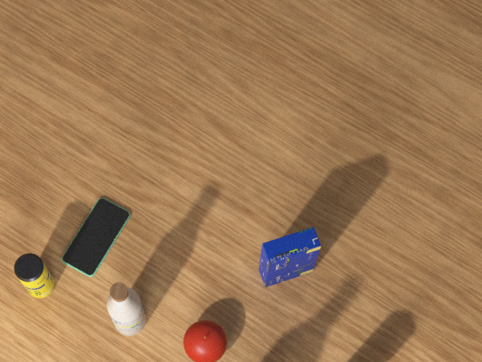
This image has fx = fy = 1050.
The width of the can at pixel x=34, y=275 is 0.05m.
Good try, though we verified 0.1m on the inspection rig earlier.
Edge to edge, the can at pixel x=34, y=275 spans 0.1m.
